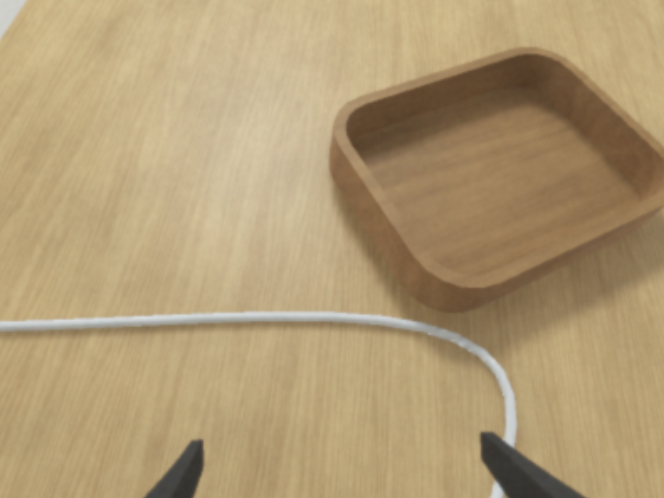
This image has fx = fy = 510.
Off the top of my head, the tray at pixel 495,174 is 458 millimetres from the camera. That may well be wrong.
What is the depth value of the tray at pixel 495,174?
About 339 millimetres.
